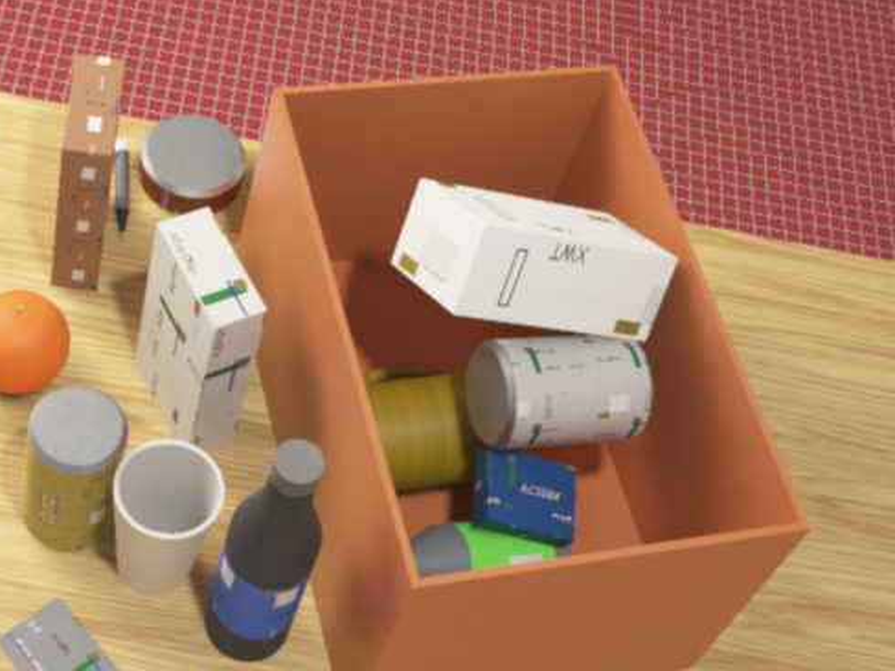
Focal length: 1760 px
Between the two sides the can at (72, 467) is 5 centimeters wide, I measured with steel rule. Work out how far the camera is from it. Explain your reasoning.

Physical span = 5.0 cm (as stated)
Opposite edges: (26, 464), (114, 472)
Apparent span = √((114 - 26)² + (472 - 464)²) = 88 px
Distance from the camera = focal length · physical span / apparent span = 1760 · 5.0 / 88 = 100.0 cm
